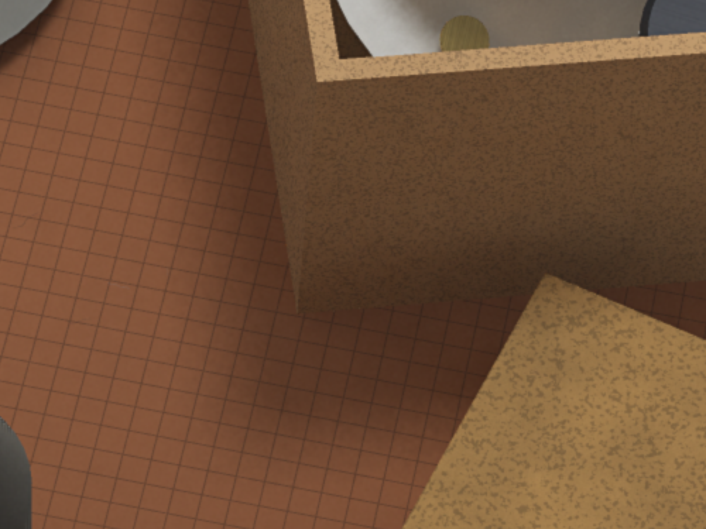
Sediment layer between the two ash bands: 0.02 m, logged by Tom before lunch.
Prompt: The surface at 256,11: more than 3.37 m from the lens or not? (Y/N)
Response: N.

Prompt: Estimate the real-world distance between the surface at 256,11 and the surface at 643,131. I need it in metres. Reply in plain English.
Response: A straight line from the surface at 256,11 to the surface at 643,131 would be 0.23 m long.

